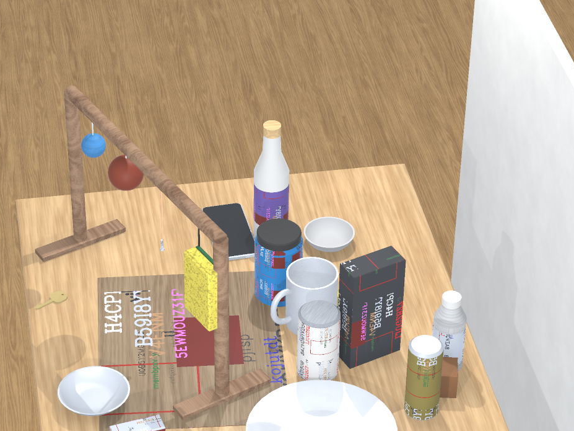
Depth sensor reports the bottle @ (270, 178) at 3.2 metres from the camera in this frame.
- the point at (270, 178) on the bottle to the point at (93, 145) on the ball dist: 0.32 metres.
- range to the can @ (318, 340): 2.94 metres.
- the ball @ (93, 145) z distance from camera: 3.07 metres.
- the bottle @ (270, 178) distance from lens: 3.2 metres.
